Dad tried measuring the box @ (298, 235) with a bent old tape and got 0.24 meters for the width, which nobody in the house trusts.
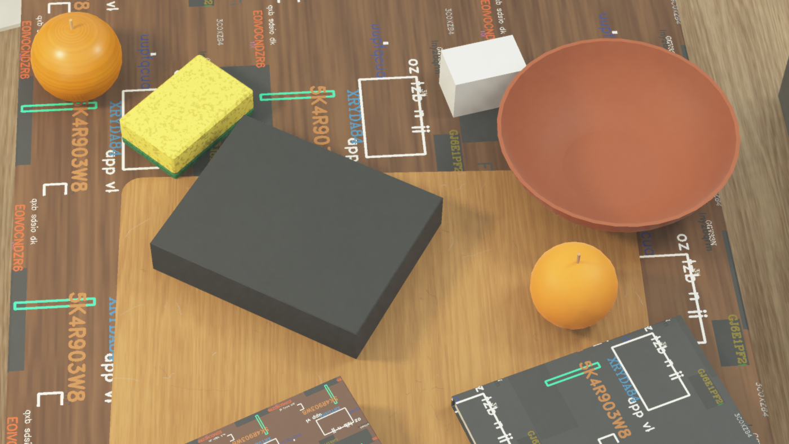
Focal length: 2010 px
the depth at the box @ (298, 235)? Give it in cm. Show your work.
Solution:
Physical span ≈ 17.9 cm
Endpoints: (192, 186), (404, 280)
Span in the image = √((404 − 192)² + (280 − 186)²) = 232 px
Distance from the camera = focal length × physical span / span in the image = 2010 × 17.9 / 232 = 155.1 cm
